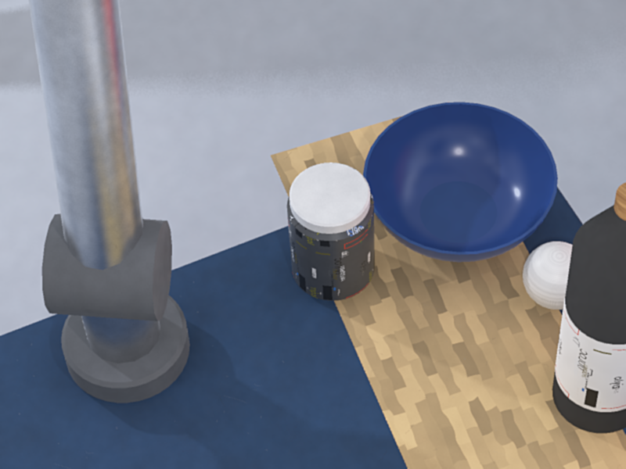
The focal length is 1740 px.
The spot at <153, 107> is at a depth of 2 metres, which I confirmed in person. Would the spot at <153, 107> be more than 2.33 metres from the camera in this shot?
No.
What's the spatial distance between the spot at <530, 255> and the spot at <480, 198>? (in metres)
0.09
